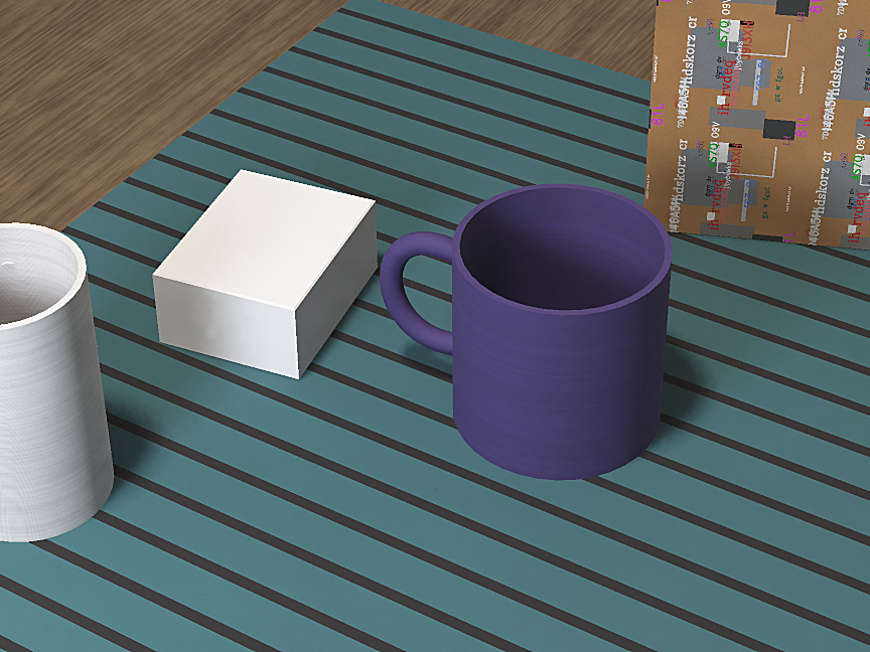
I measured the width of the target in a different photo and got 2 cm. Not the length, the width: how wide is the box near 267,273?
around 8.5 cm
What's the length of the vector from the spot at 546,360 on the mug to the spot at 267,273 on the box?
around 14.7 cm
